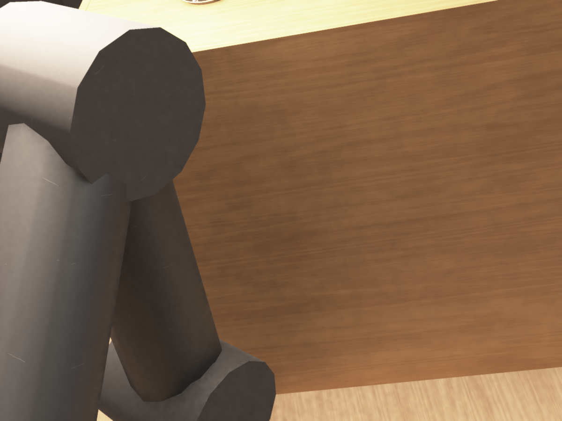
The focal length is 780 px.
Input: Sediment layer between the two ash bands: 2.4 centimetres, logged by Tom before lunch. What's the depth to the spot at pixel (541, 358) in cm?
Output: 80.8
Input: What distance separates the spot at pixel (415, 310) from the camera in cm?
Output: 76.4
